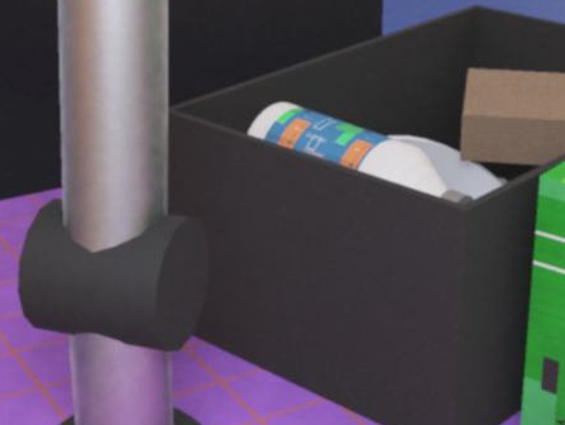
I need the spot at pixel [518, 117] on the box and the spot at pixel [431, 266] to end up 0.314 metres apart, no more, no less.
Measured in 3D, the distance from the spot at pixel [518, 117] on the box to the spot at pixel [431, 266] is 0.233 metres.
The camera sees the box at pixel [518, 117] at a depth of 0.998 metres.
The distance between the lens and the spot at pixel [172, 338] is 0.74 metres.
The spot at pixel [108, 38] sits 0.685 metres from the camera.
